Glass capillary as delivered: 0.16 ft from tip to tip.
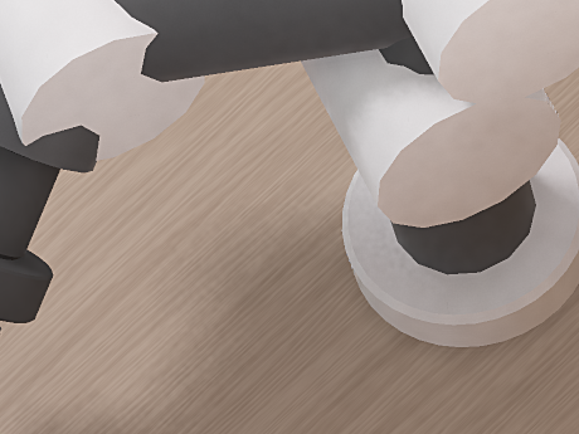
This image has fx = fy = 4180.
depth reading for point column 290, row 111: 7.7 ft.
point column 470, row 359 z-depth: 7.4 ft.
